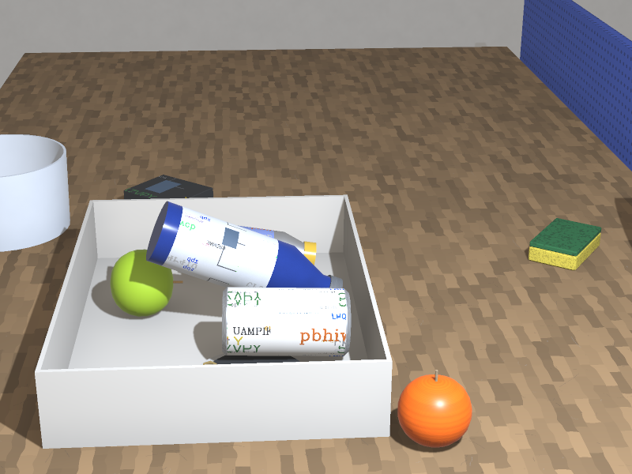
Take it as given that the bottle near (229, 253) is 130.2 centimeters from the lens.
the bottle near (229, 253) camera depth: 130.2 centimeters
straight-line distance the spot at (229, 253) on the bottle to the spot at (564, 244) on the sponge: 51.9 centimeters
